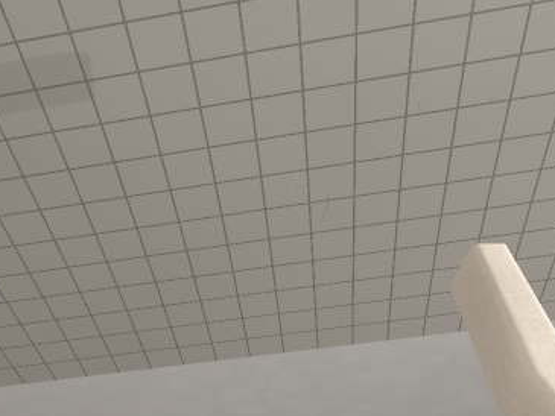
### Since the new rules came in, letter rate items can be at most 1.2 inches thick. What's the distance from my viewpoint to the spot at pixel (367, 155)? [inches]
8.2 inches

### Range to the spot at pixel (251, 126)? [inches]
7.6 inches

